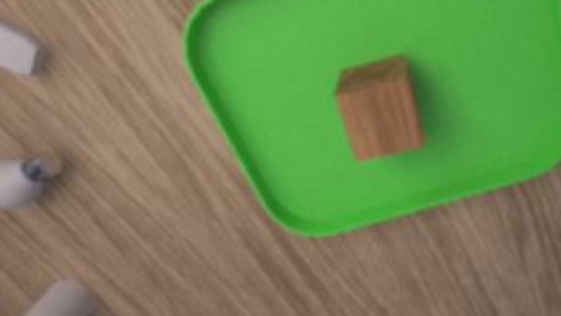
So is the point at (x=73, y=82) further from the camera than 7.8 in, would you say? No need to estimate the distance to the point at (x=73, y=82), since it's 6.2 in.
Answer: No.
